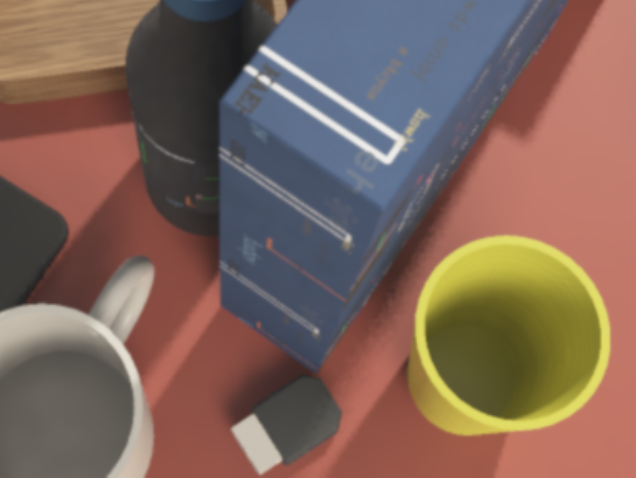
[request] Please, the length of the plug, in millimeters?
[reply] 43 mm
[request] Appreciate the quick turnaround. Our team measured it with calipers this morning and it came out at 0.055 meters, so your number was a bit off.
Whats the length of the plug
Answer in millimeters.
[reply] 55 mm
